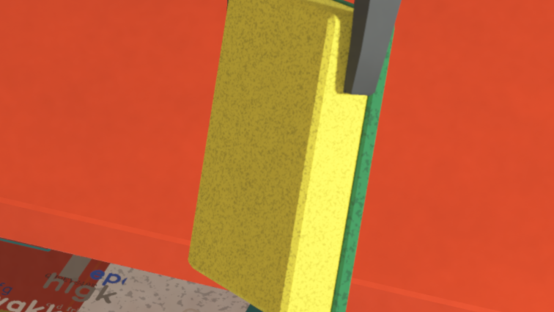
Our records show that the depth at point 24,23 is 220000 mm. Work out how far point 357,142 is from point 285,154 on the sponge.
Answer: 26 mm
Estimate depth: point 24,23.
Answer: That 220000 mm doesn't fit this picture. I'd estimate 1439 mm.
